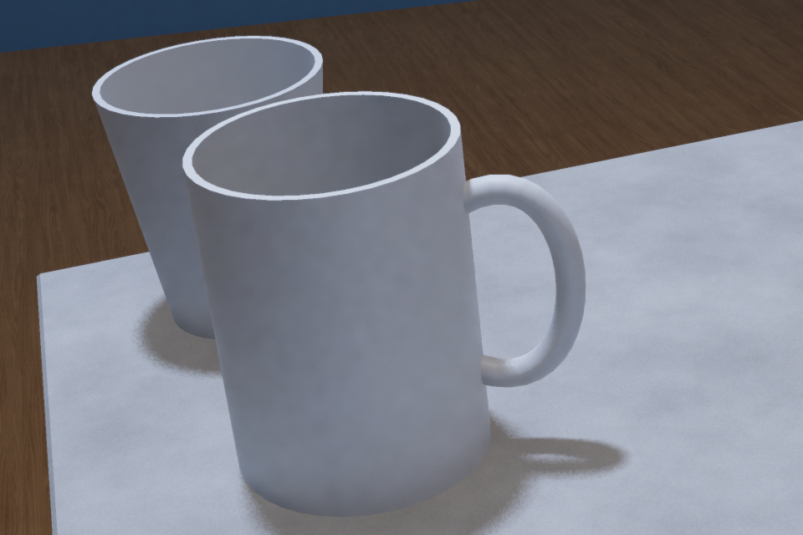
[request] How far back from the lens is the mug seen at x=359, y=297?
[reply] I'd say 47.3 cm.
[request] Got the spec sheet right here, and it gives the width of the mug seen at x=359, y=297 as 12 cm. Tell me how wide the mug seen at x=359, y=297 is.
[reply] 12 cm
